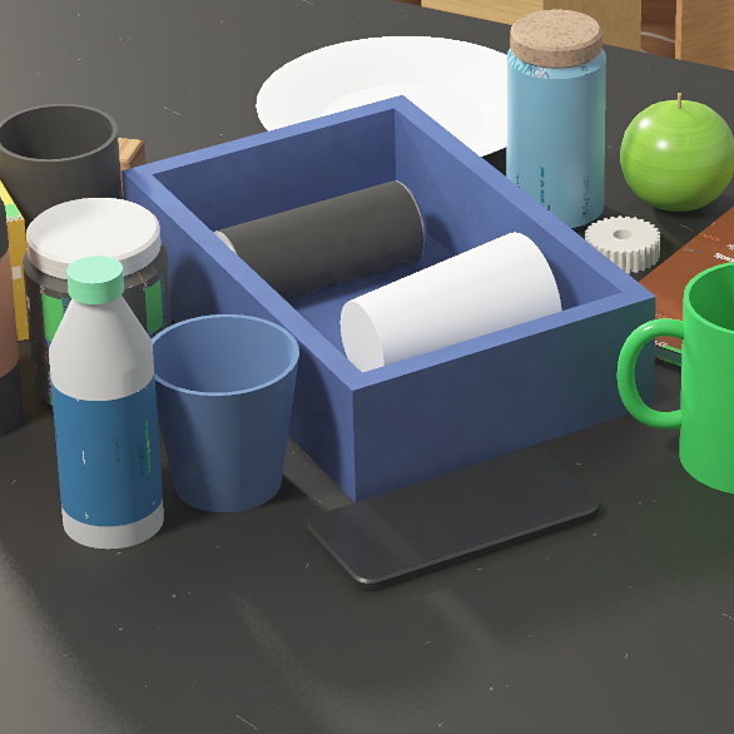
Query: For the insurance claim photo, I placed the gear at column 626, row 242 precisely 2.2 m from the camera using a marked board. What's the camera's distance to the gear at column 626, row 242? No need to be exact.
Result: The depth is 2.2 m.
